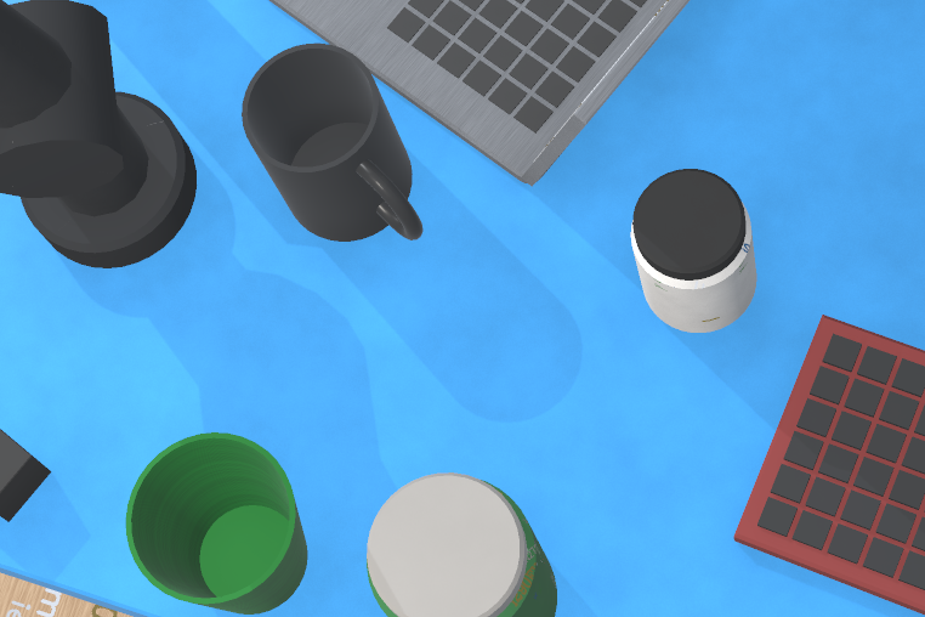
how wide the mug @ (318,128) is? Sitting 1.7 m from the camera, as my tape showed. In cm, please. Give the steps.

Distance from the camera = 170.0 cm (given)
Opposite edges: (271, 180), (393, 125)
Apparent span = sqrt((393 - 271)^2 + (180 - 125)^2) = 134 px
Focal length ≈ 2480 px
Physical span = distance from the camera * apparent span / focal length = 170.0 * 134 / 2480 = 9.2 cm
